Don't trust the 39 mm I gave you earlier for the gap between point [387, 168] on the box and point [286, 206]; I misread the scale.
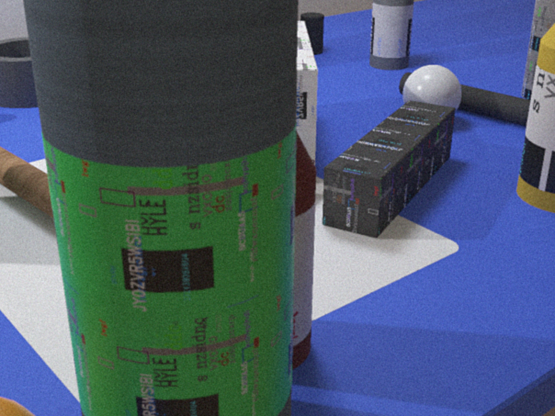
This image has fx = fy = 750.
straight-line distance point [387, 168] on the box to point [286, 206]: 256 mm
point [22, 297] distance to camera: 444 mm
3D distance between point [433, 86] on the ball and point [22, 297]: 414 mm
